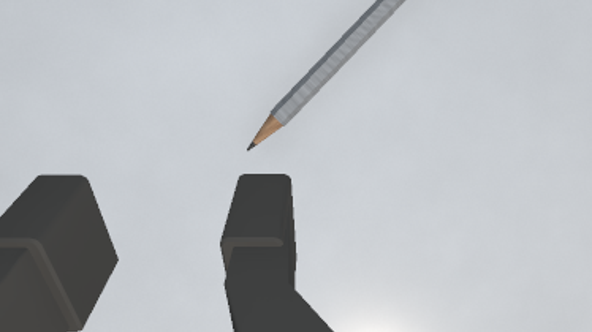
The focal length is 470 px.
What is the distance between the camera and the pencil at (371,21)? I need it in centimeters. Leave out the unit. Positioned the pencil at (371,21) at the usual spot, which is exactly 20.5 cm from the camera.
20.5
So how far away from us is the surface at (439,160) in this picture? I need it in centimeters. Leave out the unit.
22.3
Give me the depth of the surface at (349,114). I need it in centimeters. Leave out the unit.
21.8
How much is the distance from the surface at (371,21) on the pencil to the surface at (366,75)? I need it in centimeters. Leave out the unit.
2.4
